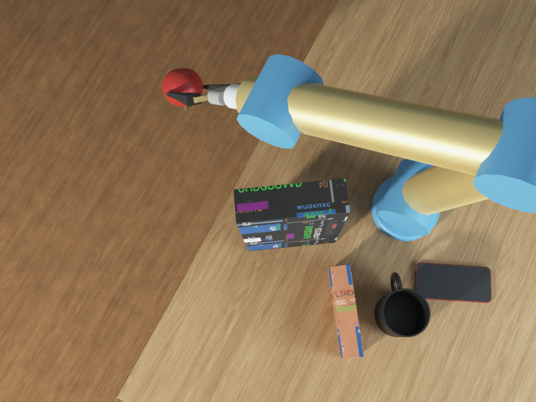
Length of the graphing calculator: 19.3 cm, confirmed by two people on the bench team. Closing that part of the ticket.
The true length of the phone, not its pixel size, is 15.4 cm.
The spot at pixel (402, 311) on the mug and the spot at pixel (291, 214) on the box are 40.1 cm apart.
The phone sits 116.2 cm from the camera.
